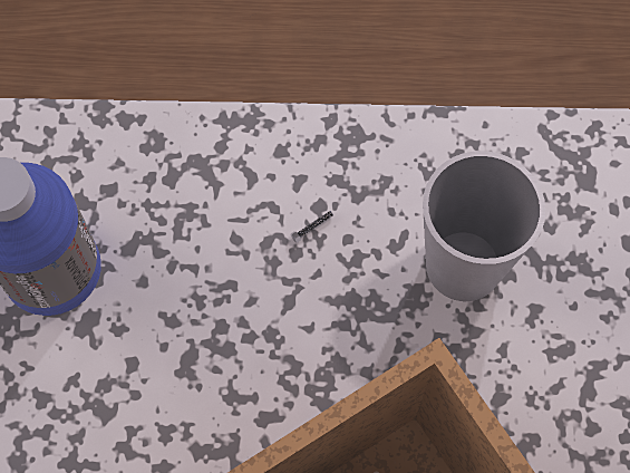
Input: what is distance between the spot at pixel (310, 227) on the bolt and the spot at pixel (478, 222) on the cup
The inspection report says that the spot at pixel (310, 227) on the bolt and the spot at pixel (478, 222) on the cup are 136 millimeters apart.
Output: 136 millimeters
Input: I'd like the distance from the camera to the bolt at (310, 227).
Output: about 942 millimeters
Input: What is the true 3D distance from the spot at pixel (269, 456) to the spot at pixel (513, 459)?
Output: about 151 millimeters
